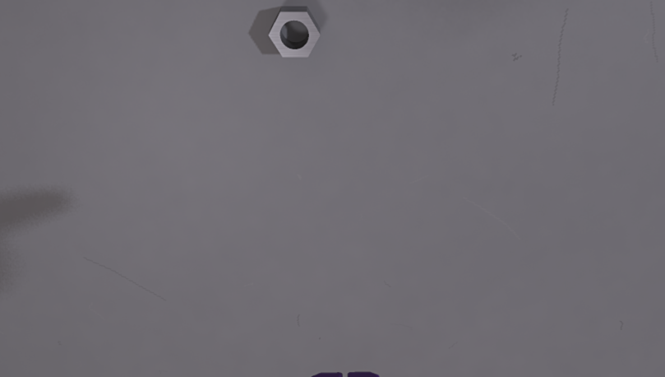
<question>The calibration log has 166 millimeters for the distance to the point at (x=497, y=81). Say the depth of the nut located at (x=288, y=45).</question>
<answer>152 millimeters.</answer>
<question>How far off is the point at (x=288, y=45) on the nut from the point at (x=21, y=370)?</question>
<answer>213 millimeters.</answer>
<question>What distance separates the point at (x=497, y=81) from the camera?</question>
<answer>166 millimeters.</answer>
